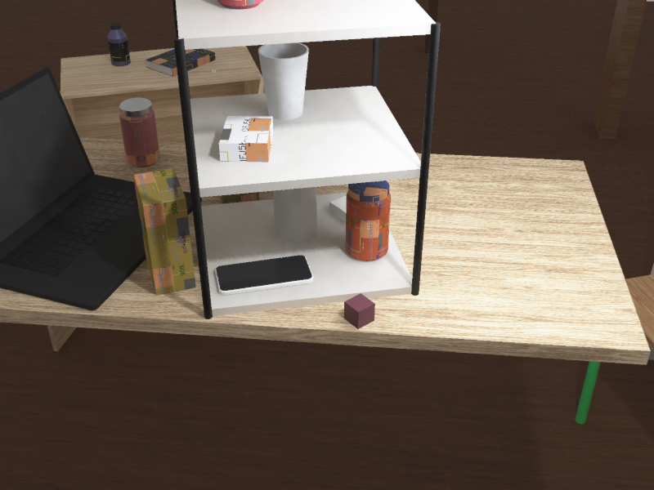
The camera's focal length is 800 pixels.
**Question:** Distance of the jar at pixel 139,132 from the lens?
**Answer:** About 1532 mm

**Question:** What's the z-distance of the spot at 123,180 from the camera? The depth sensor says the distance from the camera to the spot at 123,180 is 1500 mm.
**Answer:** 1500 mm

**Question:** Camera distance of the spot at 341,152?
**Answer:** About 1148 mm

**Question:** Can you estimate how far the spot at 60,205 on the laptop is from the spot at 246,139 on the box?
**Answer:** About 484 mm

